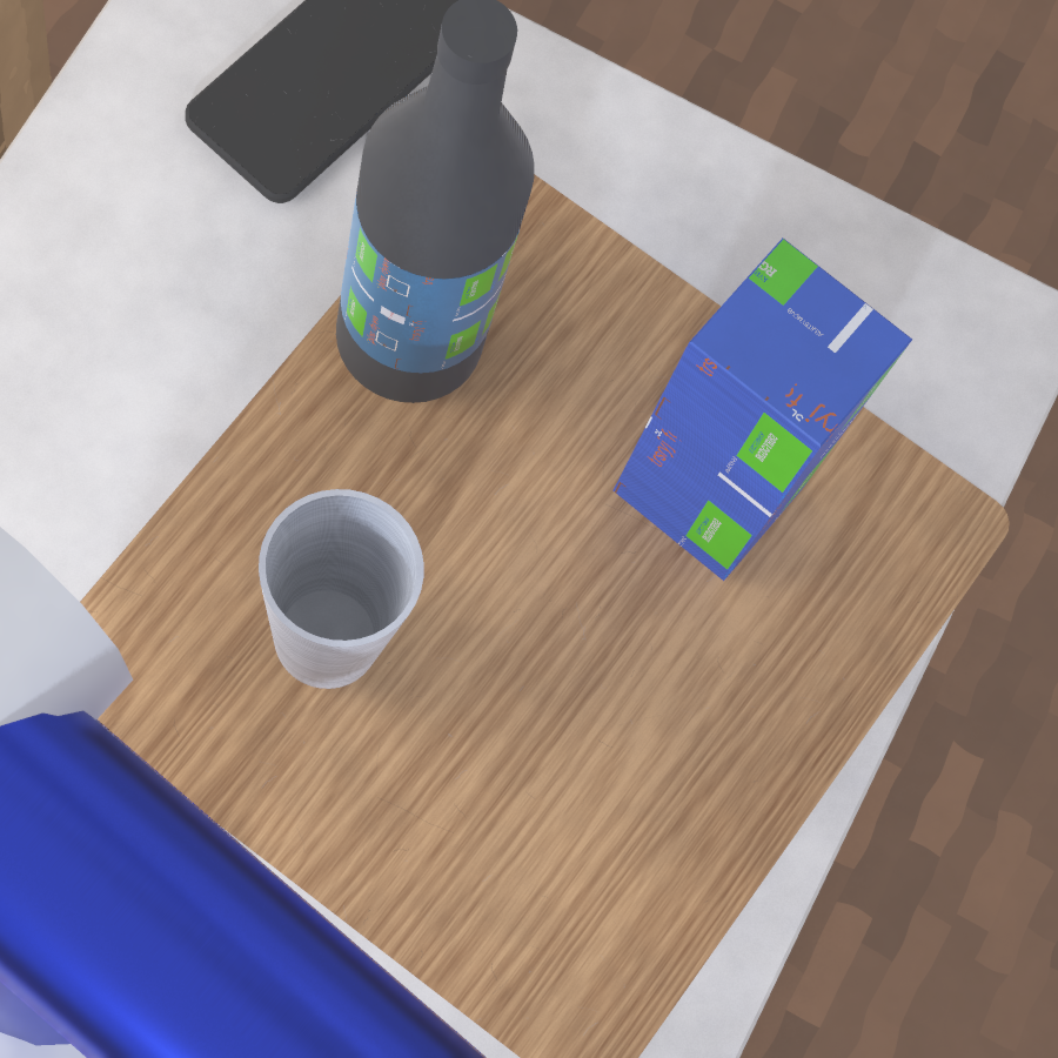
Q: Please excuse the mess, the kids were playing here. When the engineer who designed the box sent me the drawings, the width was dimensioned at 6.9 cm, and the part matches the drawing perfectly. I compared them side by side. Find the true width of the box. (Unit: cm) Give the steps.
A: Actual span ~ 6.9 cm, as given
Answer: 6.9 cm
